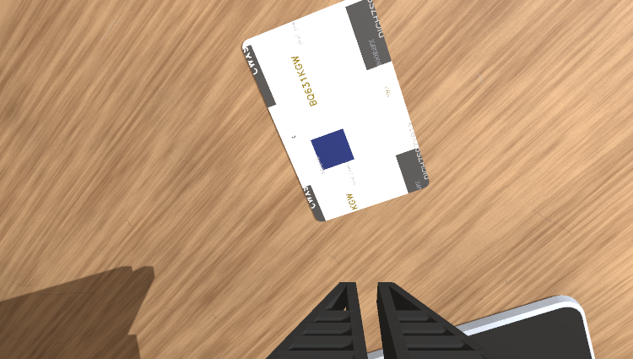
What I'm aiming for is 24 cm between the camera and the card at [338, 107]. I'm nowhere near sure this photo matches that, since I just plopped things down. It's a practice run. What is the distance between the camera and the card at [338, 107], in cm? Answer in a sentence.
The z-distance from the camera to the card at [338, 107] is 19.6 cm.

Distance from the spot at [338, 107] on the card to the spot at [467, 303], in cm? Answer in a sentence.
Taking depth into account, the spot at [338, 107] on the card and the spot at [467, 303] are 12 cm apart.

